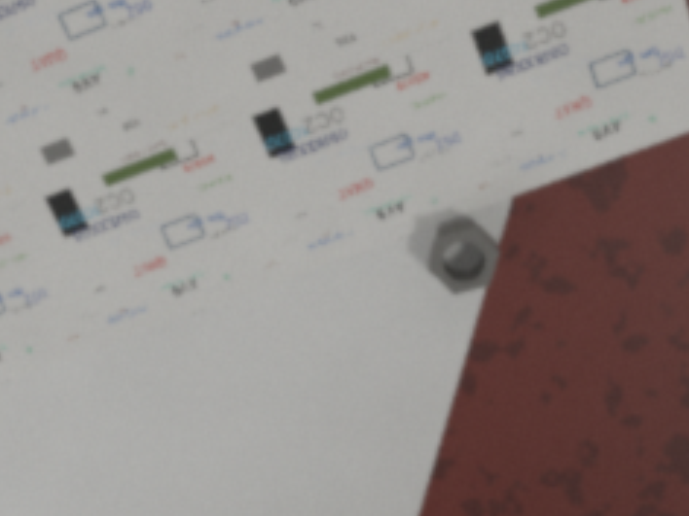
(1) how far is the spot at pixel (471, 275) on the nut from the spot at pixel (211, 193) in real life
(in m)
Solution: 0.07 m
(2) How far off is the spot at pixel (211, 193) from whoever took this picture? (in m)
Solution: 0.288 m
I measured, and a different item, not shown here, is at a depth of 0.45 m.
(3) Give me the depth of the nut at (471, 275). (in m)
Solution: 0.287 m
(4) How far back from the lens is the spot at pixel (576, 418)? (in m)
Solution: 0.305 m
